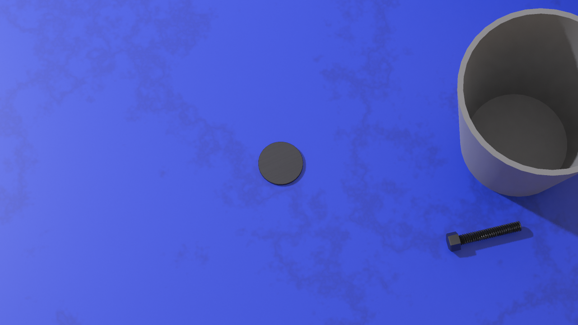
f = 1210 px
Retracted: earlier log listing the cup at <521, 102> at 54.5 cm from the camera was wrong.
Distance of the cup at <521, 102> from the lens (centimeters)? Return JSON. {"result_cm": 70.1}
